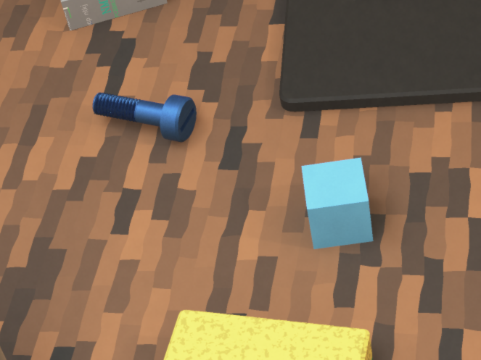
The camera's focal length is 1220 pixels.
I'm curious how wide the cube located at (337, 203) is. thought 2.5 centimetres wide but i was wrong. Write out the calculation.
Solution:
Depth ≈ 70.1 cm
Edge pixels: (306, 207), (368, 199)
Span in pixels = √((368 − 306)² + (207 − 199)²) = 63 px
Real span = depth × span in pixels / focal length = 70.1 × 63 / 1220 = 3.6 cm
